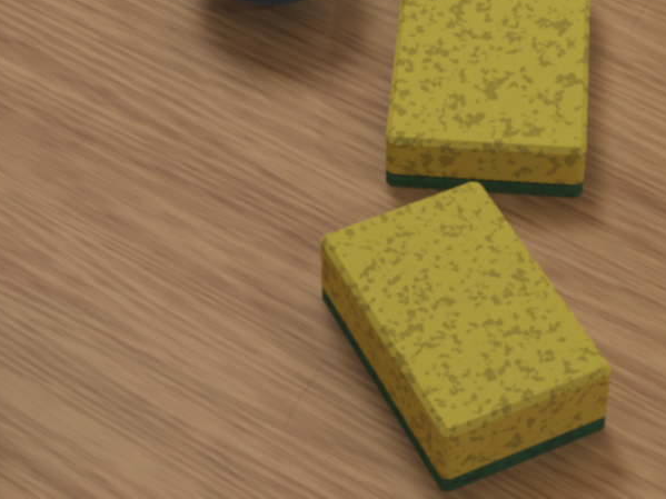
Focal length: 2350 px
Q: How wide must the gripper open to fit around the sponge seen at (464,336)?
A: Probably around 67 mm.
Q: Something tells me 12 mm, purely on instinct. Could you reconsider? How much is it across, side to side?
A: Just about 67 mm.
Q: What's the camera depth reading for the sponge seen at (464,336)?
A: Maybe 767 mm.
